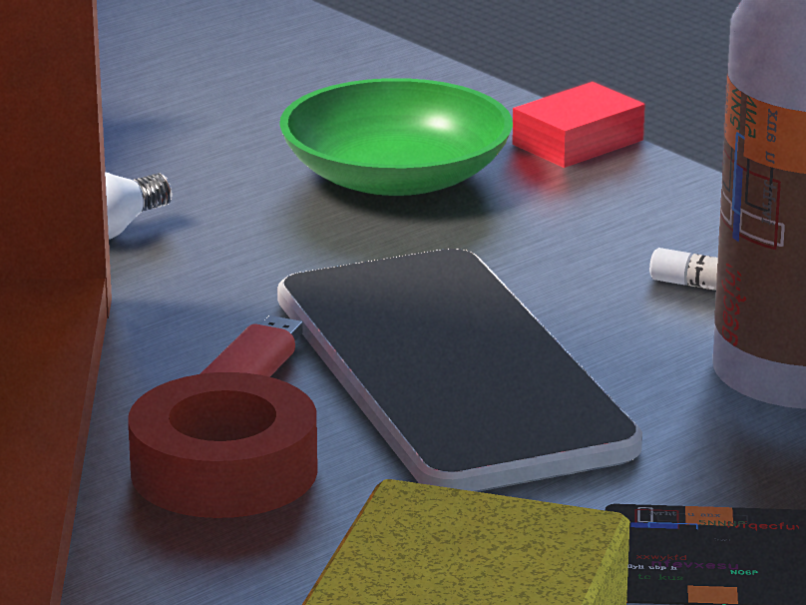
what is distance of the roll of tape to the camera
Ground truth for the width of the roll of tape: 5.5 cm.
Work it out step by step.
True span ≈ 5.5 cm (your figure)
Opposite edges: (130, 445), (316, 445)
Apparent span = 316 − 130 = 186 px
Focal length ≈ 2990 px
Distance from the camera = focal length × true span ÷ apparent span = 2990 × 5.5 ÷ 186 = 88.4 cm
